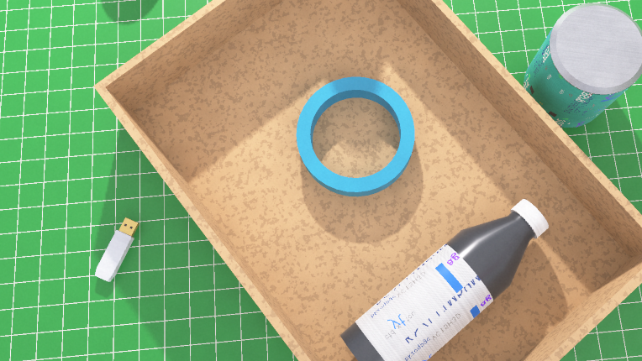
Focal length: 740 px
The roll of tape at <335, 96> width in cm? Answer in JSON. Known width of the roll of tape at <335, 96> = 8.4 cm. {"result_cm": 8.4}
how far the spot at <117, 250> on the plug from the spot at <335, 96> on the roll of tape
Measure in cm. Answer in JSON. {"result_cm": 18.9}
